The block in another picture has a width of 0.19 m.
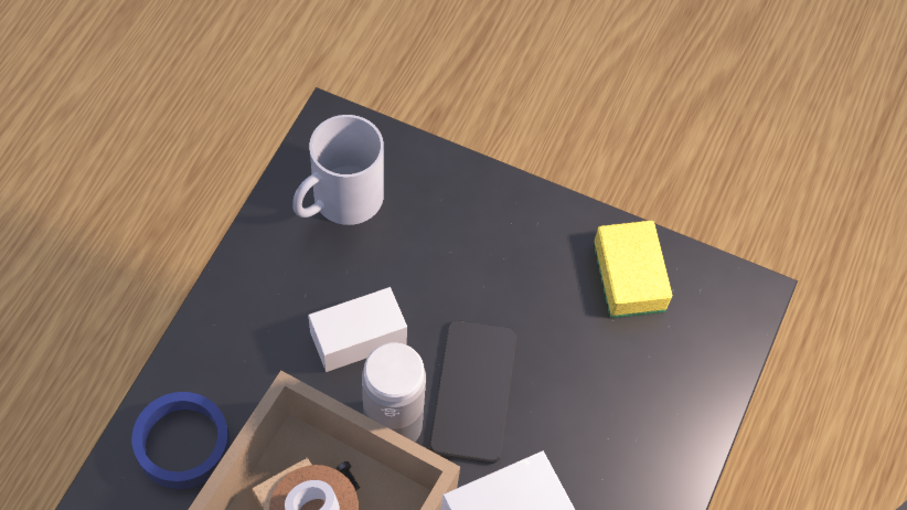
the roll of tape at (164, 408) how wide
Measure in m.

0.1

